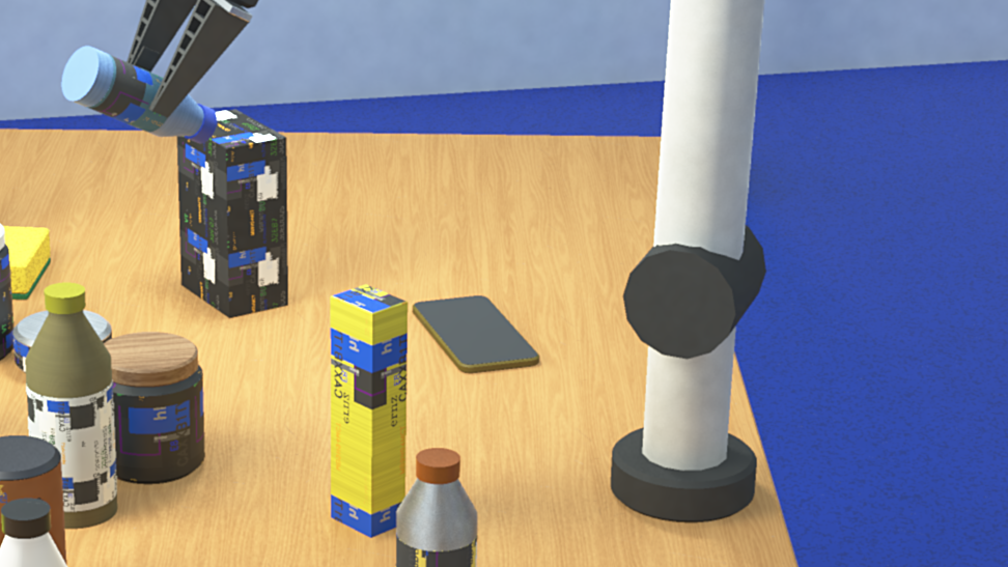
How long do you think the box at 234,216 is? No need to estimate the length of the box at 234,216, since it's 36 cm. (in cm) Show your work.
True size ≈ 36.0 cm (as stated)
No estimate is needed, so the answer is 36.0 cm.
